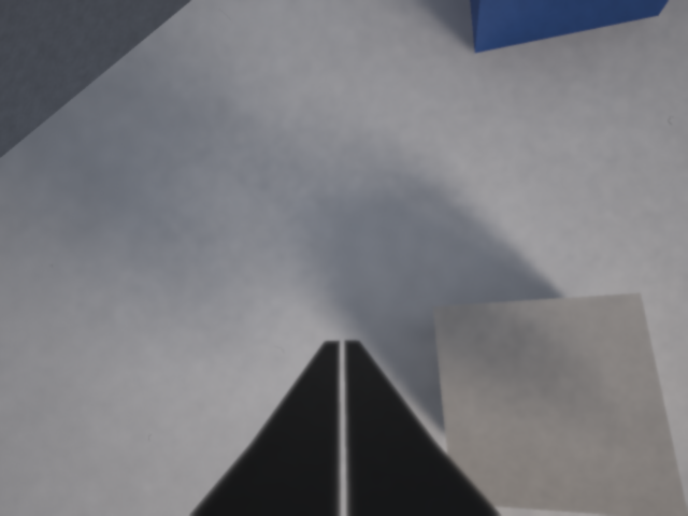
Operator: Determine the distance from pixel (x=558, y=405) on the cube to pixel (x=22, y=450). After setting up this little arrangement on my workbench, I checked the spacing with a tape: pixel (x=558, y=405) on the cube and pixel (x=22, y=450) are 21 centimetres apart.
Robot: 21 centimetres
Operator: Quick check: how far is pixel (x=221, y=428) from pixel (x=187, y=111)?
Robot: Approx. 14 centimetres
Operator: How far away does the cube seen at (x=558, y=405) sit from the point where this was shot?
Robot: Approx. 7 centimetres
